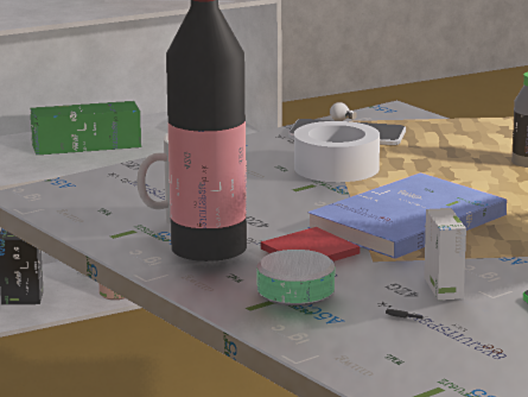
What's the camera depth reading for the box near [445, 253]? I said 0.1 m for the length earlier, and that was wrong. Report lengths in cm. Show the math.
Actual span ≈ 10.2 cm
Endpoints: (443, 300), (446, 208)
Apparent span = √((446 − 443)² + (300 − 208)²) = 92 px
Focal length ≈ 1730 px
Depth = focal length × actual span / apparent span = 1730 × 10.2 / 92 = 191.8 cm
